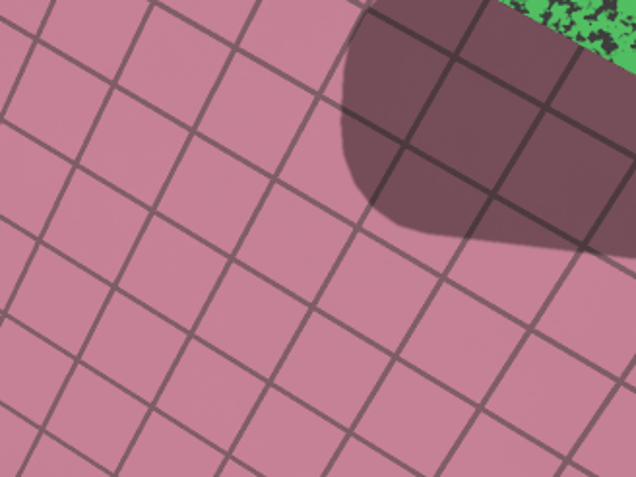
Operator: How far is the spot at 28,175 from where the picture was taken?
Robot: 257 millimetres
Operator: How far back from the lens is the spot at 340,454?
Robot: 255 millimetres
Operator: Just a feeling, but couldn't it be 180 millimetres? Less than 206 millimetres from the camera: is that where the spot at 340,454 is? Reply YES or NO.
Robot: NO
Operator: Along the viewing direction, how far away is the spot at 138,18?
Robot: 244 millimetres
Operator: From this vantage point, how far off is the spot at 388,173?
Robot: 240 millimetres
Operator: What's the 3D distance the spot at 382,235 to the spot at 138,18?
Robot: 60 millimetres
